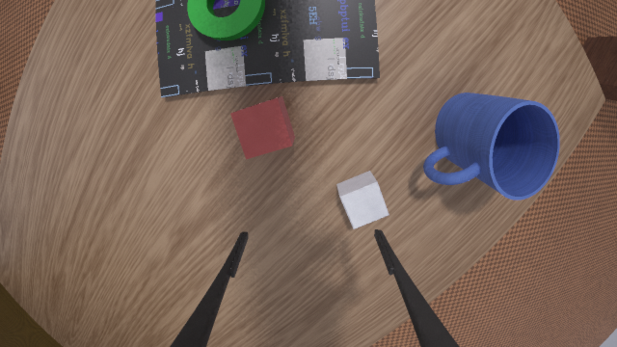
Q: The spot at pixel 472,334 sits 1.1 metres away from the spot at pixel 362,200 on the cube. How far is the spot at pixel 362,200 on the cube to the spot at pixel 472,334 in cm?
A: 110 cm
